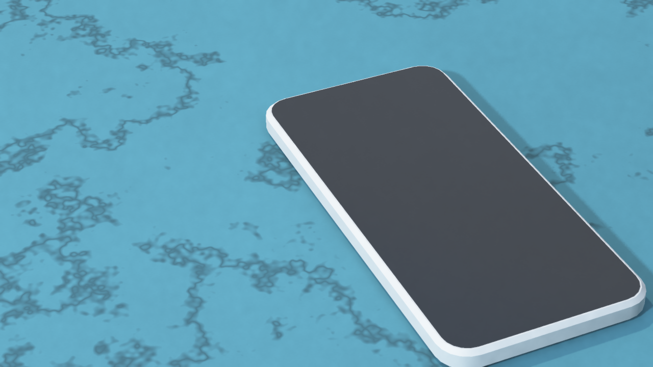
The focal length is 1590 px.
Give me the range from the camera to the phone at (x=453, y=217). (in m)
0.515 m
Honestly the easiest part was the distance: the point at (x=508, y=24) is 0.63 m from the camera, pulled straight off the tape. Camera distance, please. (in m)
0.63 m
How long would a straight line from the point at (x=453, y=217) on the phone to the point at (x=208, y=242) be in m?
0.08 m
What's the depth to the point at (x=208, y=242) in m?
0.519 m
